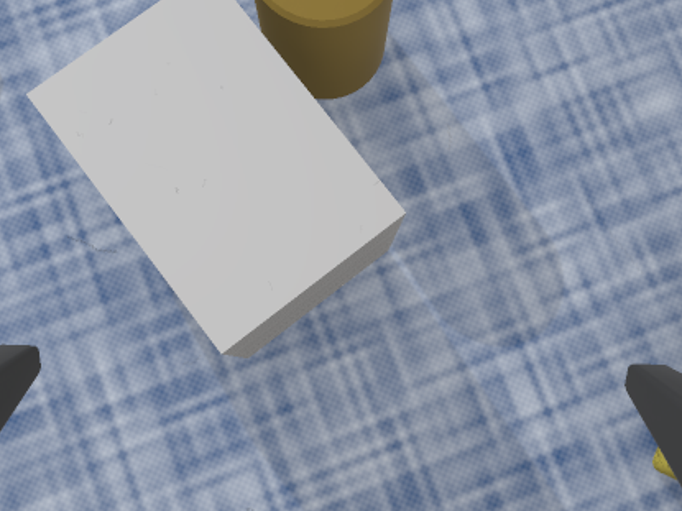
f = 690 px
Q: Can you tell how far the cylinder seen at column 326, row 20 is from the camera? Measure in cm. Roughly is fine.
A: 19 cm
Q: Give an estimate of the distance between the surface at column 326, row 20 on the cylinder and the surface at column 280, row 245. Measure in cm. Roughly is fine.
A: 6 cm
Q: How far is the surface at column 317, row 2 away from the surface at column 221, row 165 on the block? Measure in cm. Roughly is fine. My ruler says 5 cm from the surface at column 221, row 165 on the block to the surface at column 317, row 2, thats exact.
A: 5 cm
